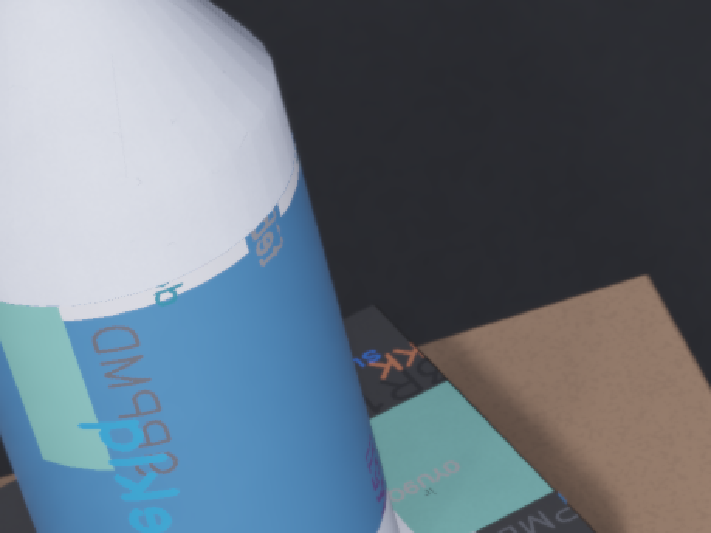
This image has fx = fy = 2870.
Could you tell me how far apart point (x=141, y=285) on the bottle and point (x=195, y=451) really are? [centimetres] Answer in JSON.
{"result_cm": 3.5}

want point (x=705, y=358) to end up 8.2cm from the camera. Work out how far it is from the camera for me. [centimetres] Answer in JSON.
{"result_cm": 85.6}

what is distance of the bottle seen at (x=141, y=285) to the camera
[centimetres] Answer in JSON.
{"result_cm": 45.6}

